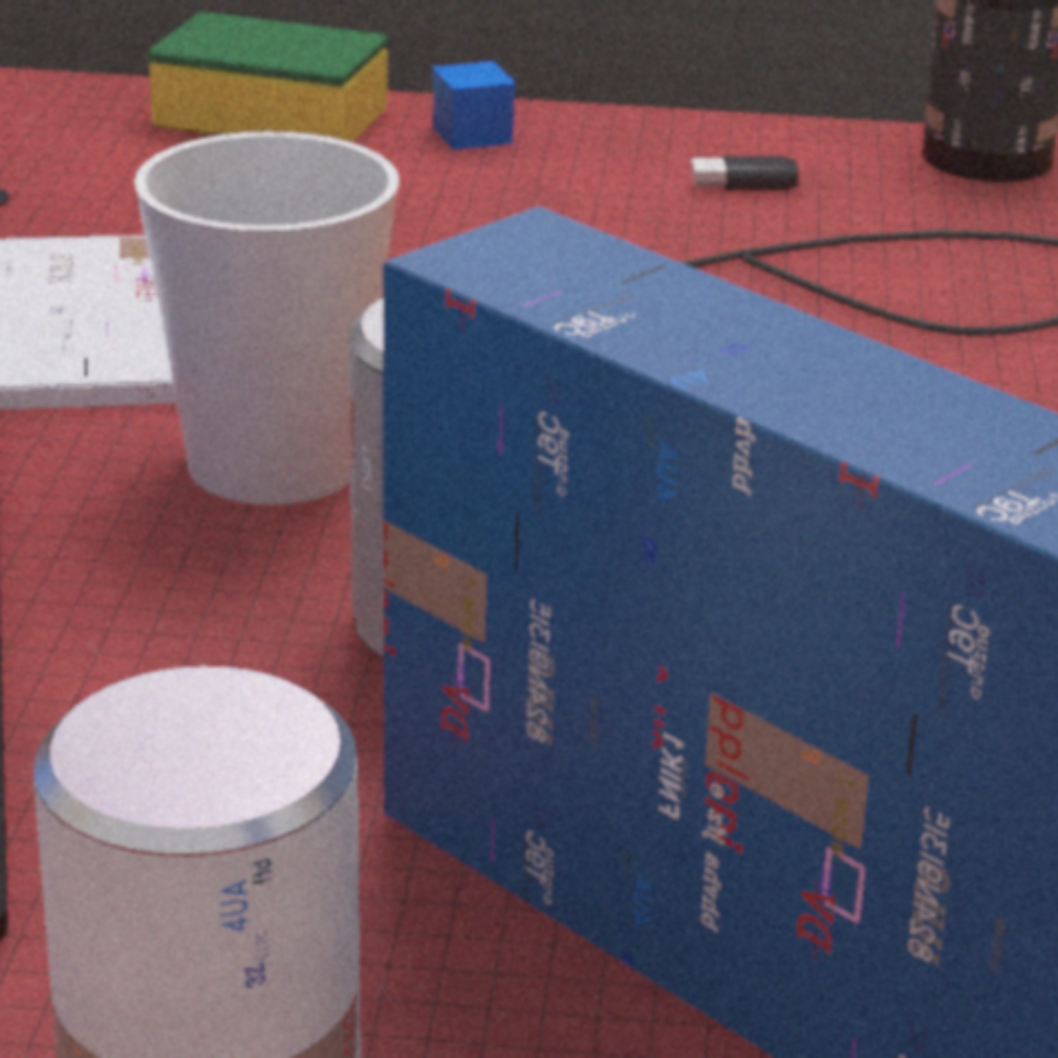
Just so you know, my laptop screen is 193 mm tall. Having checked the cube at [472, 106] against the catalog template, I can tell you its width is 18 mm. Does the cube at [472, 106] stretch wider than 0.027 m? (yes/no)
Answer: no
